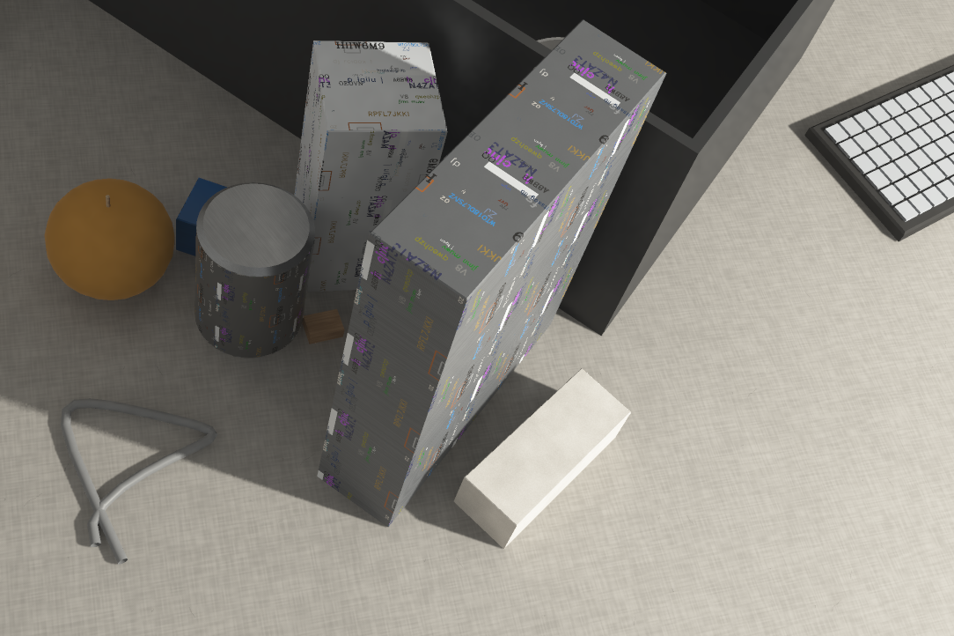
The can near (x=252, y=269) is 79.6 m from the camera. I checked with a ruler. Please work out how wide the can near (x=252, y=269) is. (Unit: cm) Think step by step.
79.6 m can't be right, so I'll go by the picture.
Depth: about 79.6 cm
Endpoints: (195, 268), (309, 272)
Apparent size = sqrt((309 - 195)^2 + (272 - 268)^2) = 114 px
Focal length: about 1240 px
True size = depth * apparent size / focal length = 79.6 * 114 / 1240 = 7.3 cm
